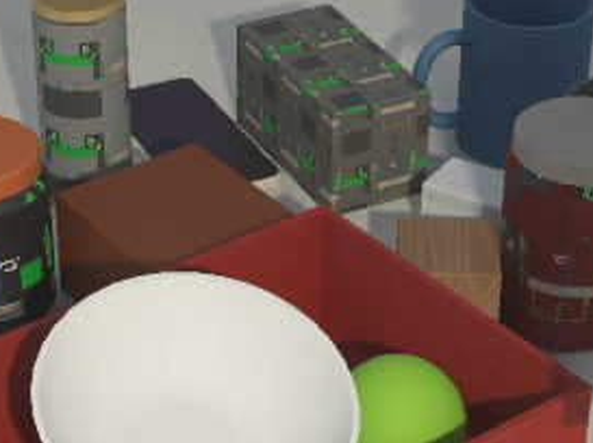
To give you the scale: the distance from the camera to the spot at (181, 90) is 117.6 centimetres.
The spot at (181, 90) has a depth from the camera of 117.6 centimetres.
